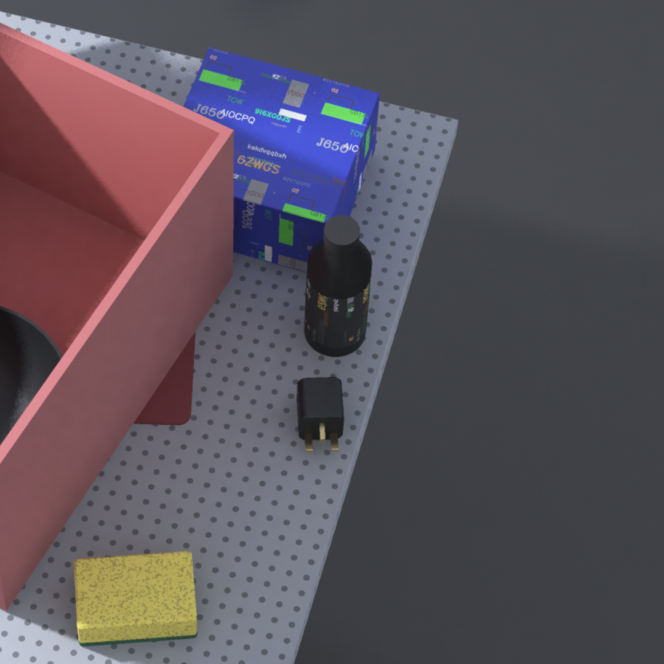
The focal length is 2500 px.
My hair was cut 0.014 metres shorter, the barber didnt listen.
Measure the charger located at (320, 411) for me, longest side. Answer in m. 0.06 metres.
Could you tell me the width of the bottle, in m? 0.05 metres.
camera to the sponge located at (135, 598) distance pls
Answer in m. 2.04 metres.
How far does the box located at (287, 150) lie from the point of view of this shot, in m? 2.2 metres.
